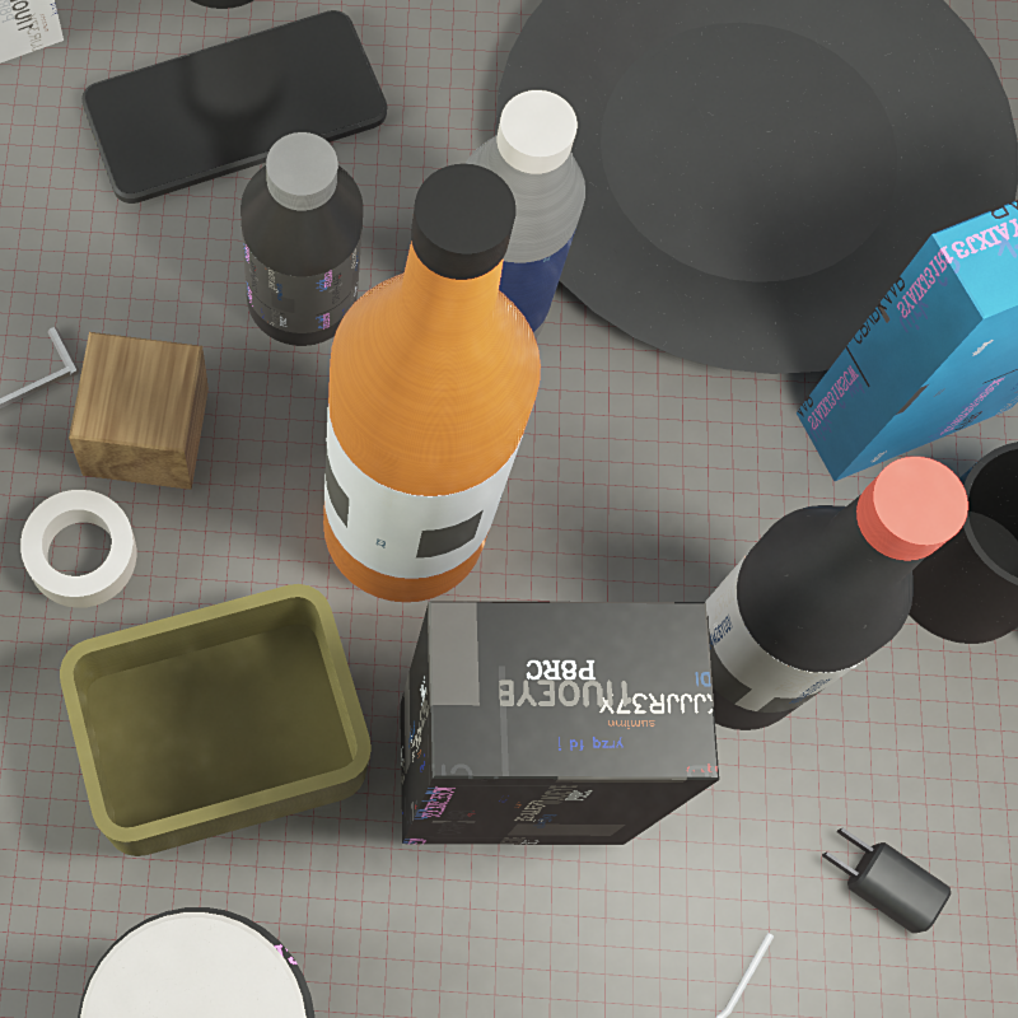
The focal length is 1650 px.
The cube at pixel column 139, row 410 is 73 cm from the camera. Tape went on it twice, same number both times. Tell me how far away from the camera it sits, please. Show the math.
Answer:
Depth = 73.0 cm (from the question)
So the depth is 73.0 cm.
